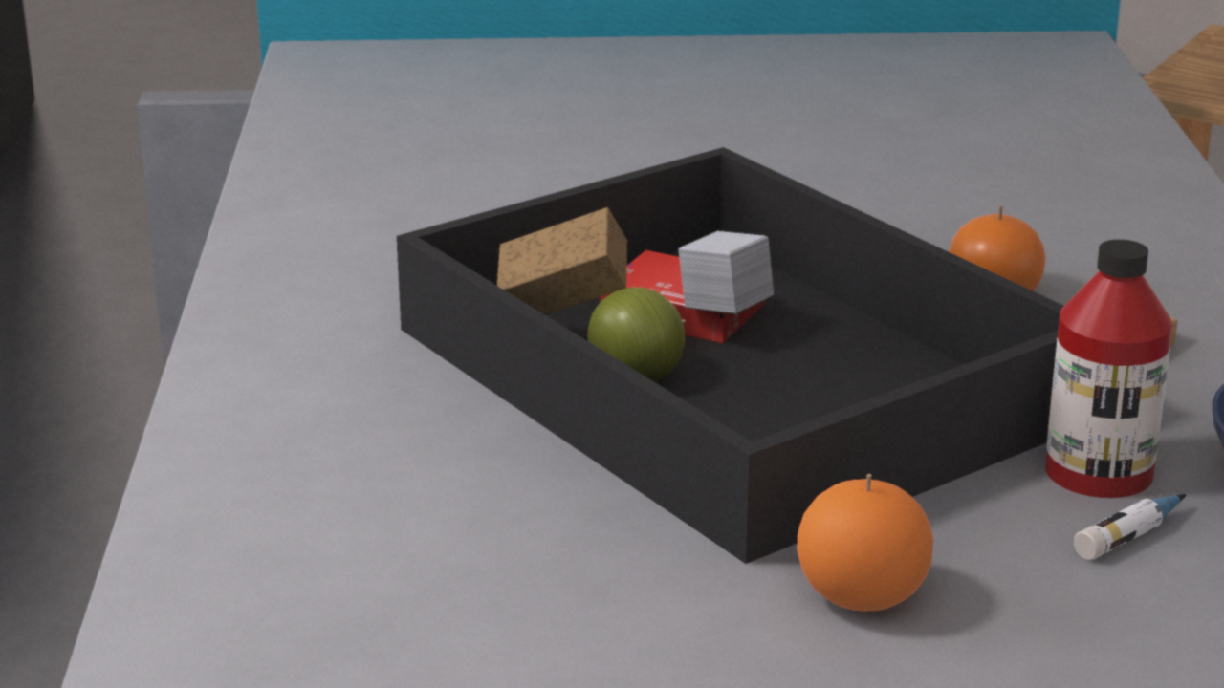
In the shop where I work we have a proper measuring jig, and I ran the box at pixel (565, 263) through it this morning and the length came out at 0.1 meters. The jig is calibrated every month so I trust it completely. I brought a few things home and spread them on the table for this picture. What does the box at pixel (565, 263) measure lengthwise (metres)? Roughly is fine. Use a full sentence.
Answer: The overall length of the box at pixel (565, 263) works out to 0.1 meters.
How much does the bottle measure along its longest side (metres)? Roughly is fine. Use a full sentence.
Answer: The true length of the bottle, not its pixel size, is 0.2 meters.
